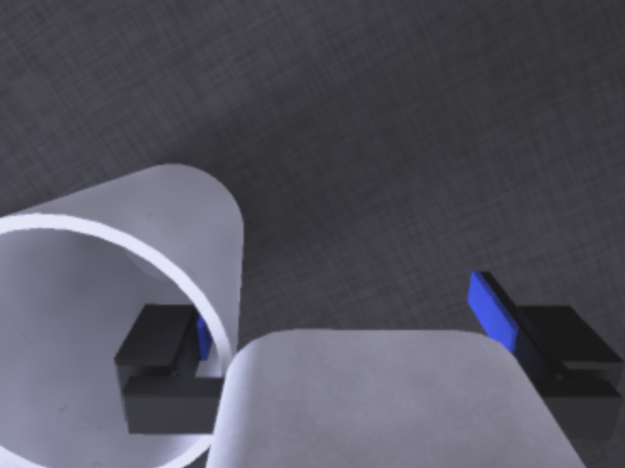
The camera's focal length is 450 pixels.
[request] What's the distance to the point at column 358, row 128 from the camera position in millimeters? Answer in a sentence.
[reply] The camera sees the point at column 358, row 128 at a depth of 161 millimeters.
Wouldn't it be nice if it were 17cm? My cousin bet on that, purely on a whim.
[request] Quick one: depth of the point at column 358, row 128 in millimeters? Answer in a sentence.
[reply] The range from the camera to the point at column 358, row 128 is 161 millimeters.
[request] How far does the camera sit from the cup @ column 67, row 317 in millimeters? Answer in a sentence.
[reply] The camera is separated from the cup @ column 67, row 317 by 145 millimeters.
